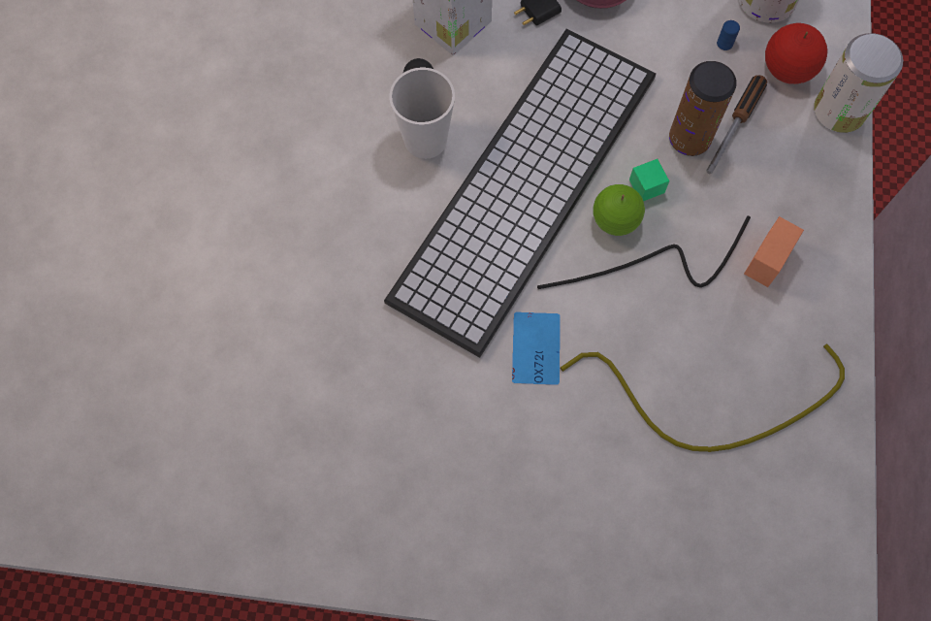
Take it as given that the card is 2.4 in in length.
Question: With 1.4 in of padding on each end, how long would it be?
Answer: 5.2 in

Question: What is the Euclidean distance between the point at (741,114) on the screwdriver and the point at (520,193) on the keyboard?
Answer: 8.4 in

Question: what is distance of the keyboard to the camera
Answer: 35.2 in

